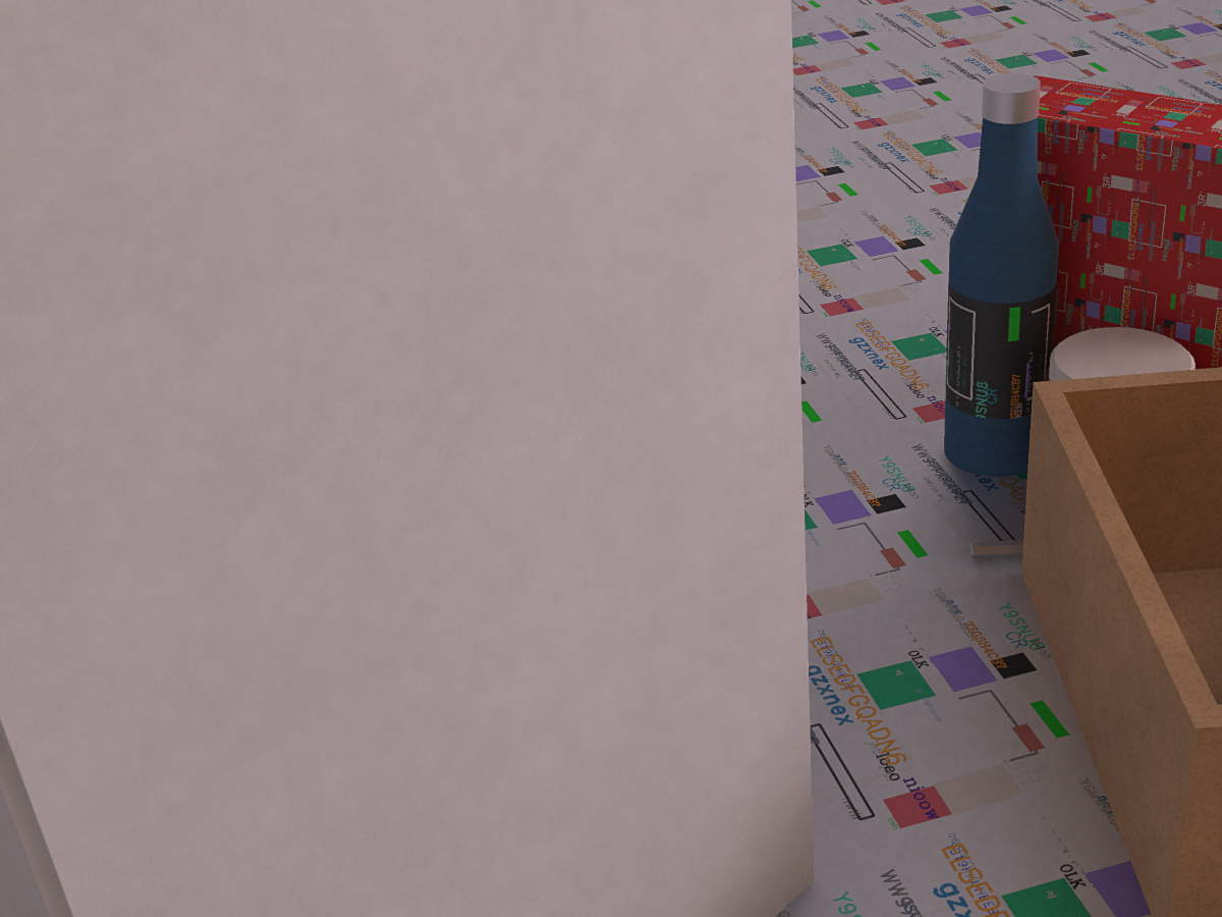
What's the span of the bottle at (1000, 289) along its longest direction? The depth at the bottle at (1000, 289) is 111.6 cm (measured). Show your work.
Distance = 111.6 cm, as given
Edge pixels: (997, 476), (1009, 73)
Size in the image = √((1009 - 997)² + (476 - 73)²) = 403 px
Focal length ≈ 1650 px
Actual size = distance × size in the image / focal length = 111.6 × 403 / 1650 = 27.3 cm
